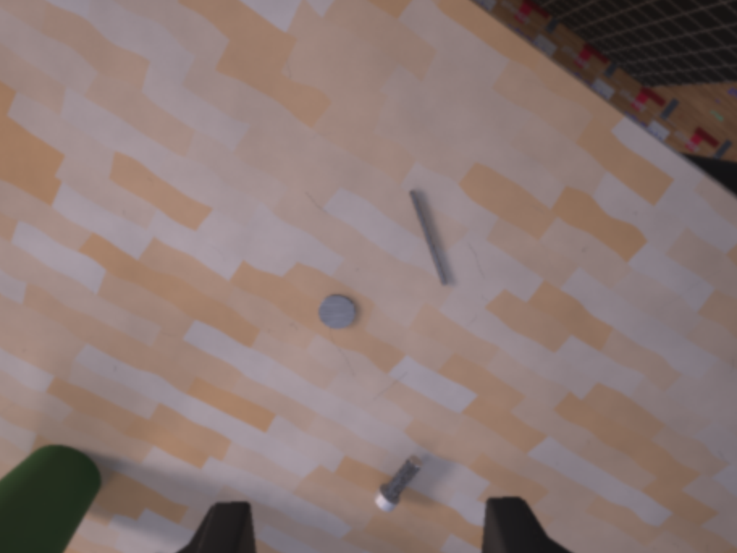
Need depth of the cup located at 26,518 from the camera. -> 10.4 inches
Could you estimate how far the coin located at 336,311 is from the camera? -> 11 inches
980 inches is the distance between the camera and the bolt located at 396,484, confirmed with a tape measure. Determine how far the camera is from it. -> I think there's been a mix-up: it looks like 12.1 inches, not 980 inches.
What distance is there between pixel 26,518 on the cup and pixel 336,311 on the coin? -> 7.8 inches
